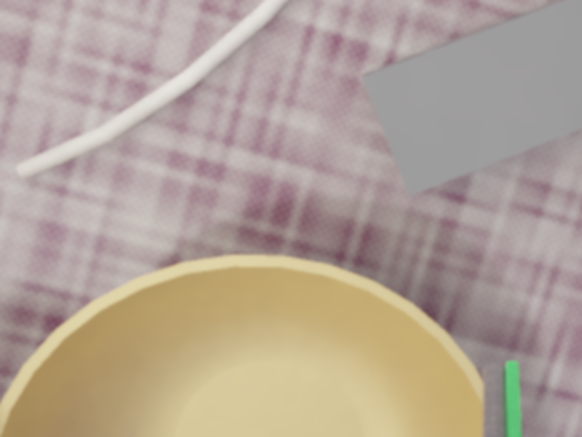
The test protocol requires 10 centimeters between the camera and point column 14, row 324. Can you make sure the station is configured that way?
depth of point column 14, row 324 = 28.9 centimeters
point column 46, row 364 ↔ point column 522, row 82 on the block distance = 15.1 centimeters
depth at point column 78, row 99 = 27.3 centimeters
